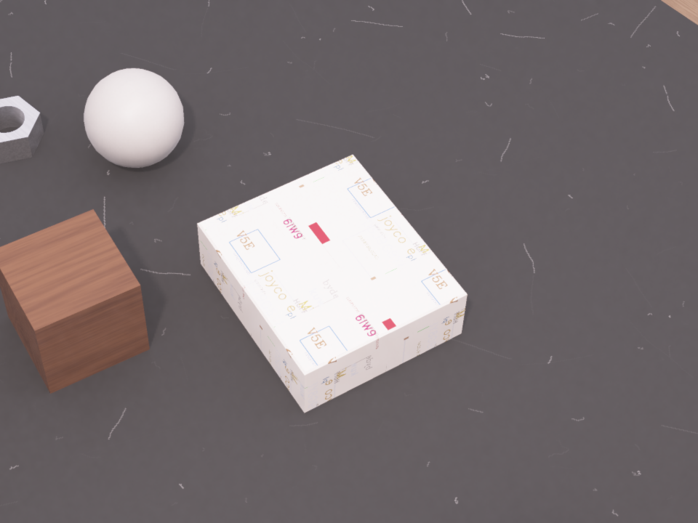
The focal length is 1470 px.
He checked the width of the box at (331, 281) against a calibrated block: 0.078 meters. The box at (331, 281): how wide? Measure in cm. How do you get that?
Actual span = 7.8 cm (from the question)
So the width is 7.8 cm.
